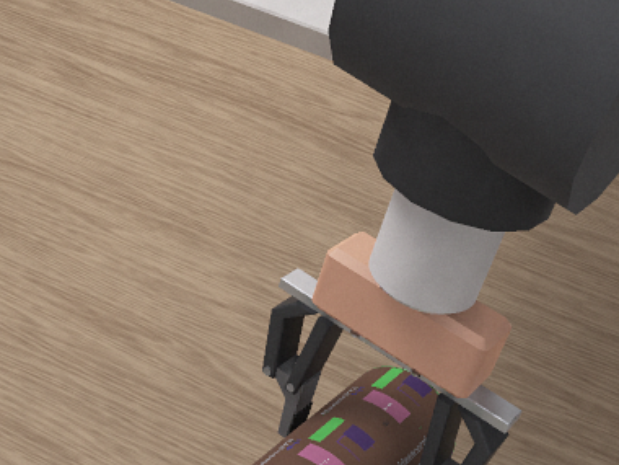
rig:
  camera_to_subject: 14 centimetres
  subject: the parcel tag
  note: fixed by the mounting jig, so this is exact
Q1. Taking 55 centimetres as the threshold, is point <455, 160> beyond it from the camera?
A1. no

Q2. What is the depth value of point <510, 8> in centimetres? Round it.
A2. 38

